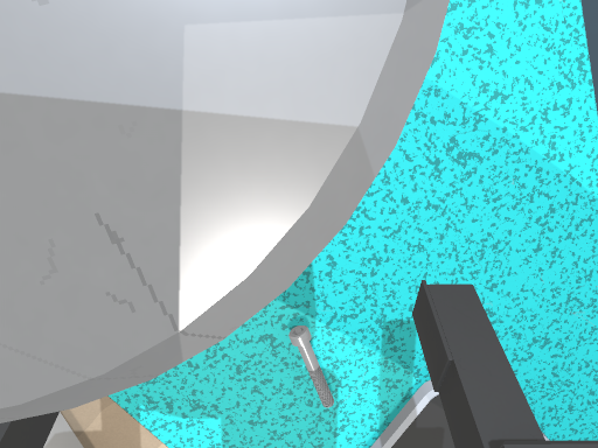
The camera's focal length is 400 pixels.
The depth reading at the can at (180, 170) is 23 millimetres.
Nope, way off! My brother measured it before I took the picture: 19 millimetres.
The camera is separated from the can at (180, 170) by 19 millimetres.
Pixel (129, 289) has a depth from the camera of 20 millimetres.
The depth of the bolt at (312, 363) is 125 millimetres.
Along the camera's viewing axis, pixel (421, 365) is 137 millimetres out.
